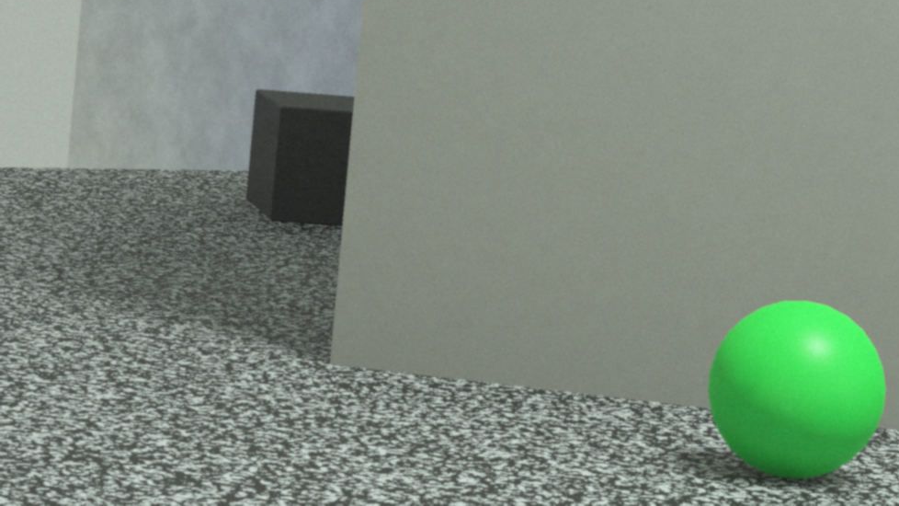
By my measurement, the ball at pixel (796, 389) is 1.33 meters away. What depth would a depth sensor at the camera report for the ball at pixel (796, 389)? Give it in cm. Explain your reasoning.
Distance ~ 133.0 cm (as stated)
No estimate is needed, so the answer is 133.0 cm.
